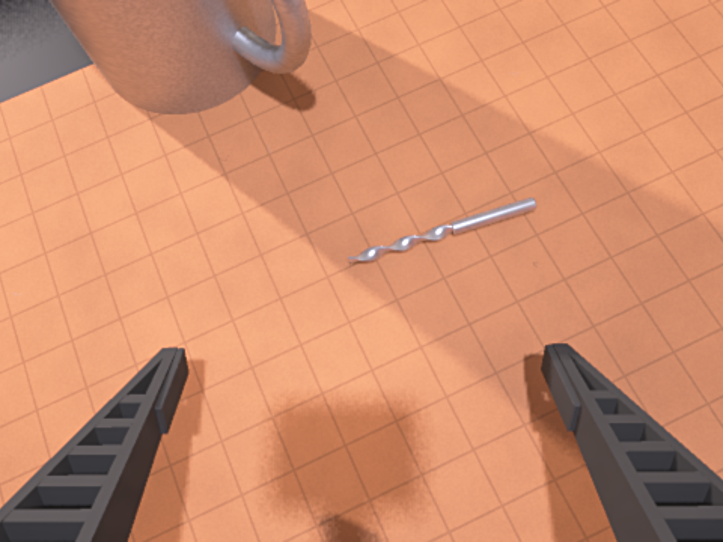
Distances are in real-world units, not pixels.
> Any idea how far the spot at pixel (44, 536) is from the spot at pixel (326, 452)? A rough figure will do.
around 0.1 m
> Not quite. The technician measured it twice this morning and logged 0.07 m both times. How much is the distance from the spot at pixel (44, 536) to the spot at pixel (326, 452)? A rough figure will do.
0.07 m
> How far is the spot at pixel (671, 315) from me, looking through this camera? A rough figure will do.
around 0.16 m
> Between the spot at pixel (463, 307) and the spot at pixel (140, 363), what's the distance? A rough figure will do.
around 0.09 m
